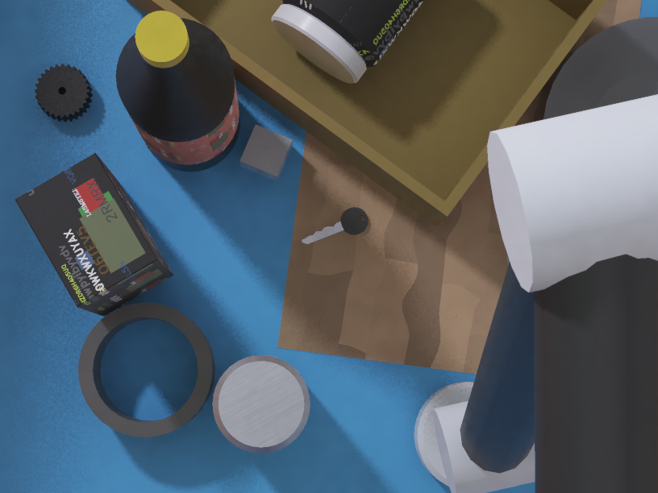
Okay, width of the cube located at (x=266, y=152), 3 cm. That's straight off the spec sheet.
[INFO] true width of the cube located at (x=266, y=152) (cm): 3
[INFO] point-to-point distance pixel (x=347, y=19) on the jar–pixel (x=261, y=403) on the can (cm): 27
